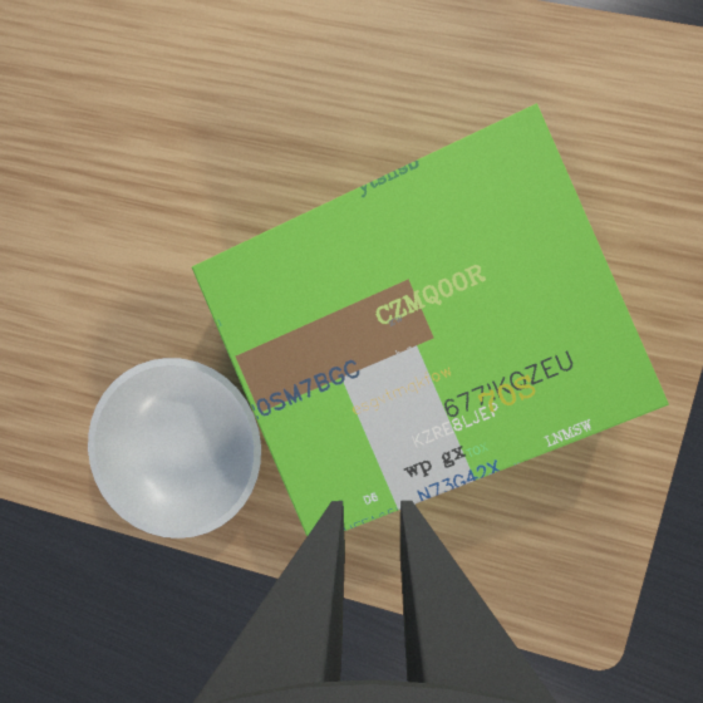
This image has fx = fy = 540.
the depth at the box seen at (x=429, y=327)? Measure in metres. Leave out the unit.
0.185
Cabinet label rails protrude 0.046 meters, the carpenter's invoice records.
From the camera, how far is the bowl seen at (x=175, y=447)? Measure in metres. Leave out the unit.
0.243
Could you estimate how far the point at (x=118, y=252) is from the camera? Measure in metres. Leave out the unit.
0.247
